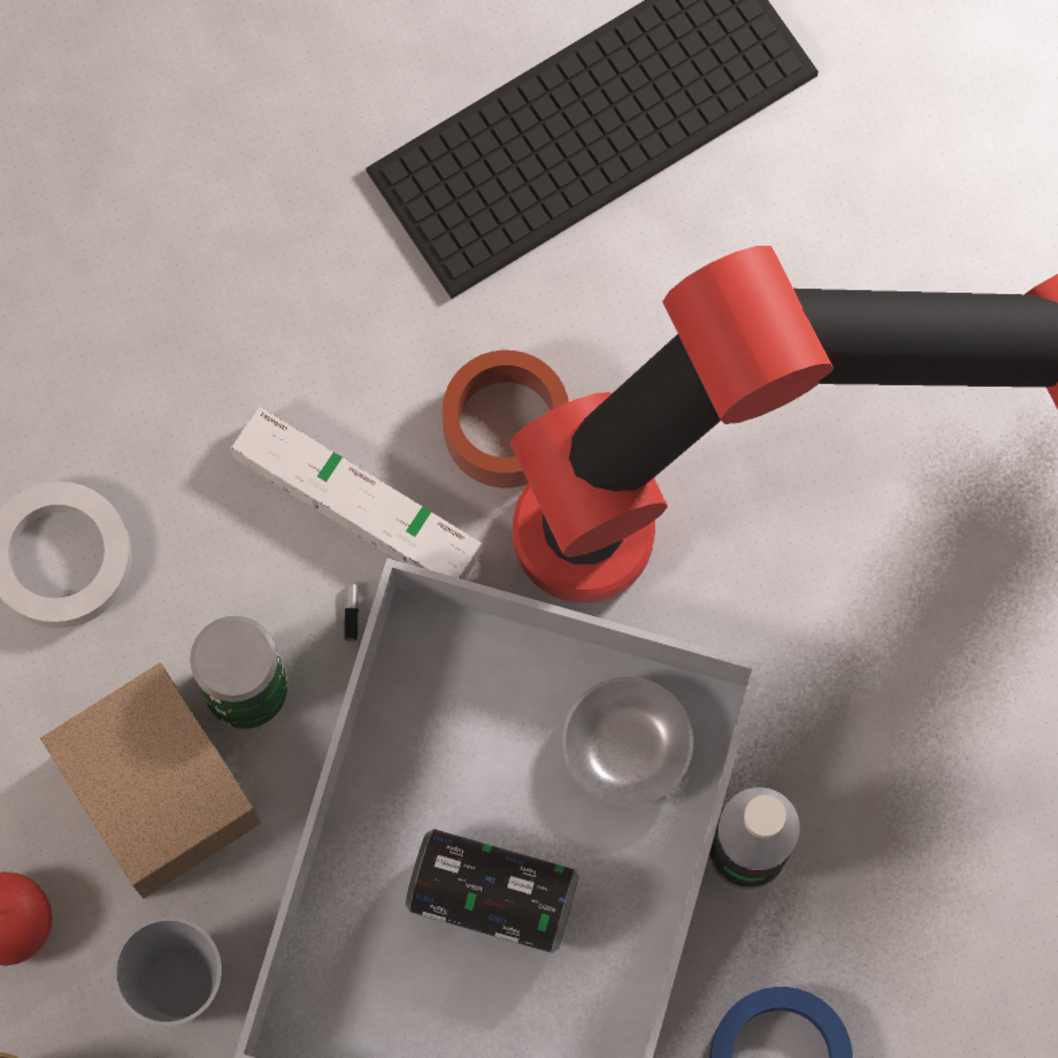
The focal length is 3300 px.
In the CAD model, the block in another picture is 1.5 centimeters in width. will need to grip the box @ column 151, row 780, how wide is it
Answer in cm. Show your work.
Depth ≈ 250.4 cm
Opposite edges: (91, 818), (211, 742)
Span in pixels = √((211 − 91)² + (818 − 742)²) = 142 px
Real span = depth × span in pixels ÷ focal length = 250.4 × 142 ÷ 3300 = 10.8 cm
